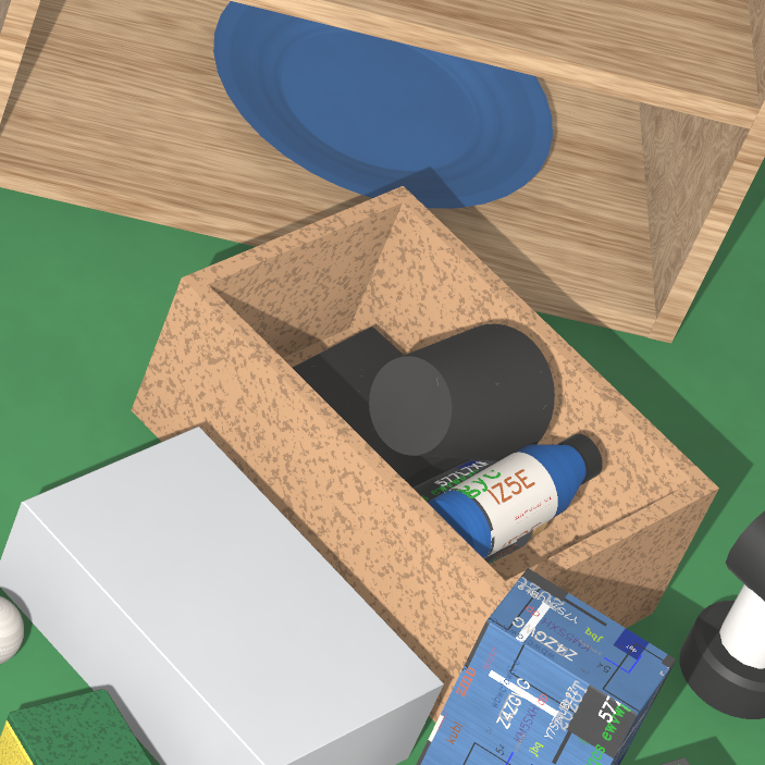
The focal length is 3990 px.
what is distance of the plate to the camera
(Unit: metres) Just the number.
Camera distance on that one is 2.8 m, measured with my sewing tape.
2.8
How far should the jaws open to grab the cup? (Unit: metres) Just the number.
0.08
